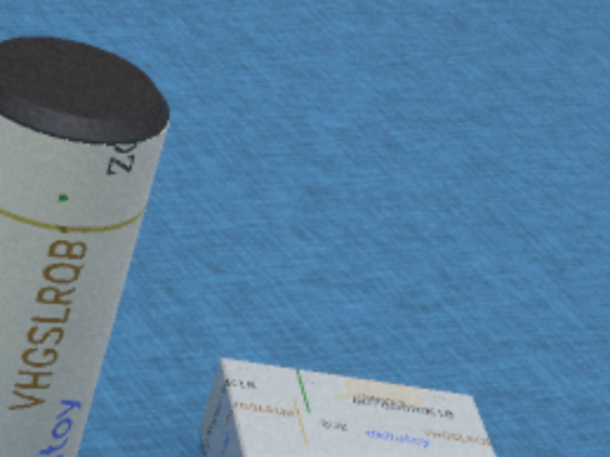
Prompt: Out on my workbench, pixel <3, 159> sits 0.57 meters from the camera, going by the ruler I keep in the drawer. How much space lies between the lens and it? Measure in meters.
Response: 0.57 meters

